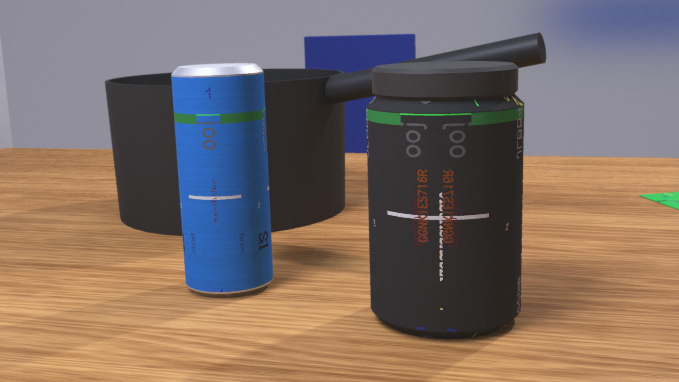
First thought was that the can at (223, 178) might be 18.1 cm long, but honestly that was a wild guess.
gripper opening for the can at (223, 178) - 5.1 cm.
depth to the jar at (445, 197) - 38.7 cm.
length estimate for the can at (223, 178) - 13.4 cm.
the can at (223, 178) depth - 46 cm.
